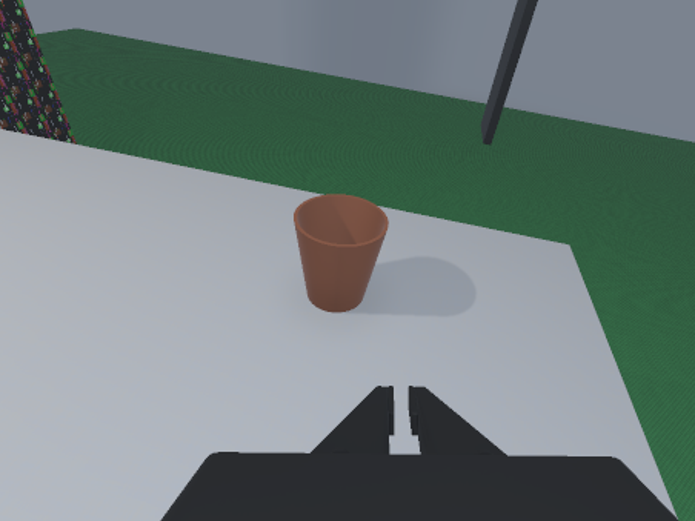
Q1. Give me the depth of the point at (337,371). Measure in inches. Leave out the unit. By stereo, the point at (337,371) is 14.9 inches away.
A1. 14.9

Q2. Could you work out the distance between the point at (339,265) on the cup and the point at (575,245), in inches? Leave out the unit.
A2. 108.7

